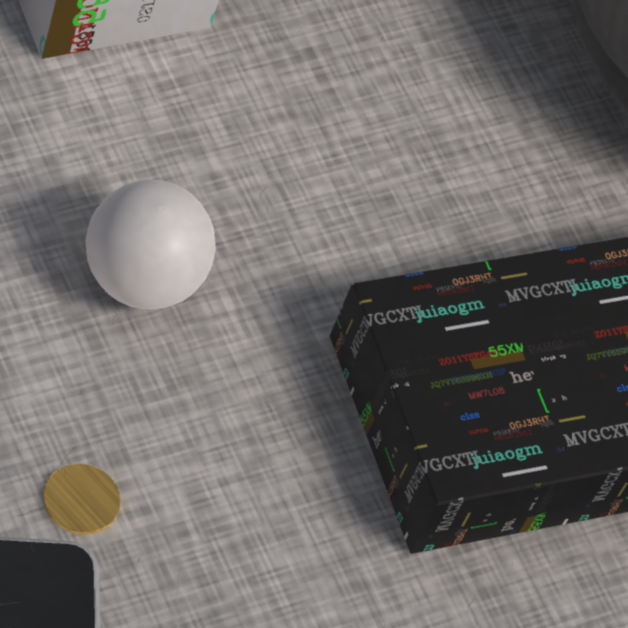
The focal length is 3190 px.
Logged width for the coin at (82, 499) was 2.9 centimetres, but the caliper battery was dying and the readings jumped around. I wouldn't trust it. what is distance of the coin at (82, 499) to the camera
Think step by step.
Real size: about 2.5 cm
Edges: (45, 486), (118, 511)
Size in the image = sqrt((118 - 45)^2 + (511 - 486)^2) = 77 px
Distance = focal length * real size / size in the image = 3190 * 2.5 / 77 = 103.6 cm
